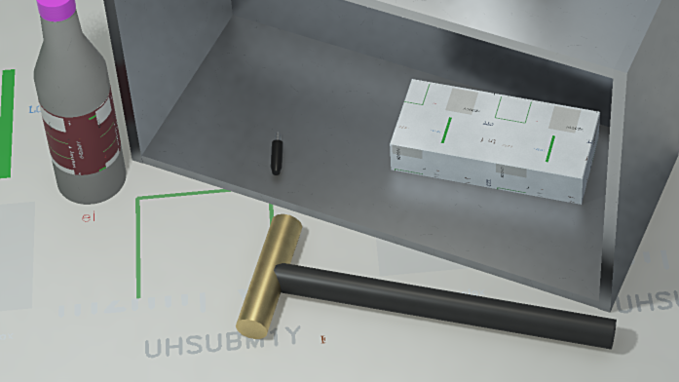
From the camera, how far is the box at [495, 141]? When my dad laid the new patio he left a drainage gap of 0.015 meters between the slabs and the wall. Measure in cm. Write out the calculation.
True size ≈ 17.1 cm
Edge pixels: (396, 122), (592, 158)
Apparent size = √((592 - 396)² + (158 - 122)²) = 199 px
Focal length ≈ 2220 px
Distance from the camera = focal length · true size / apparent size = 2220 · 17.1 / 199 = 190.8 cm
